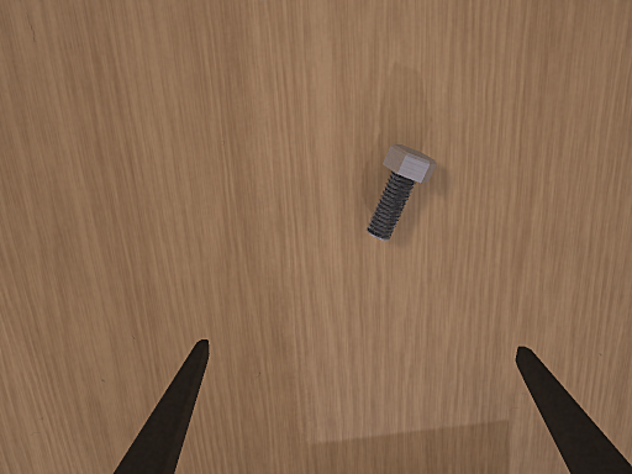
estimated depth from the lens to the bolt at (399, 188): 199 mm
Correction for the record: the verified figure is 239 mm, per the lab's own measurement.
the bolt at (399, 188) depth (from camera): 239 mm
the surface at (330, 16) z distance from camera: 227 mm
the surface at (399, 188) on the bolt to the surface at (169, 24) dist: 115 mm
